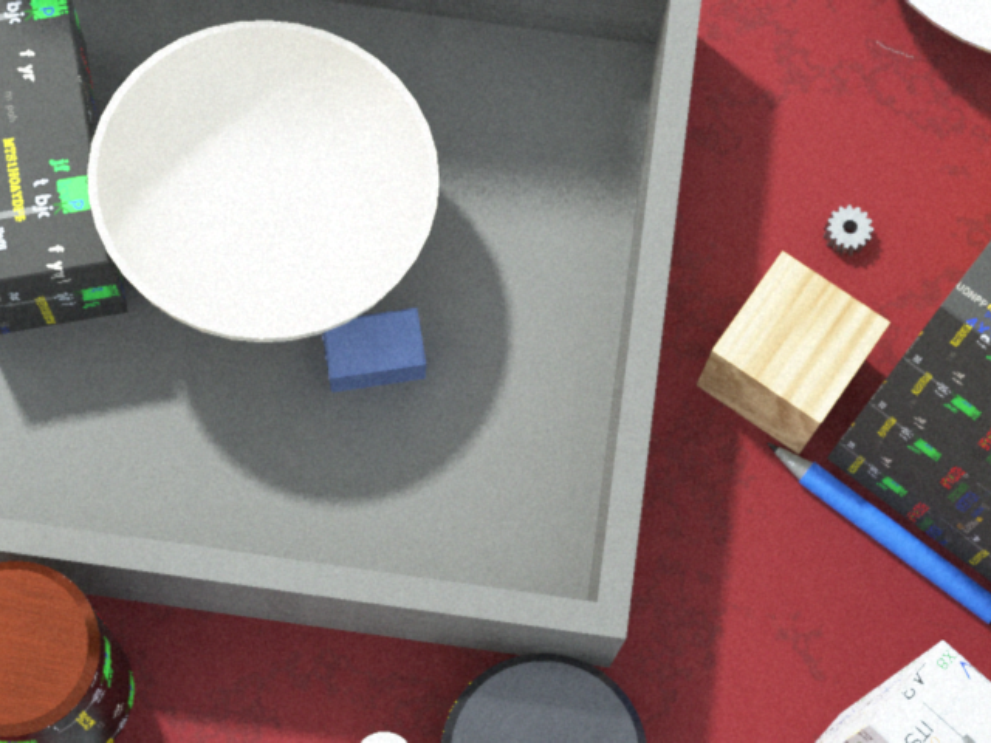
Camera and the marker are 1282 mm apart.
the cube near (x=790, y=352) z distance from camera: 1253 mm
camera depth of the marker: 1282 mm
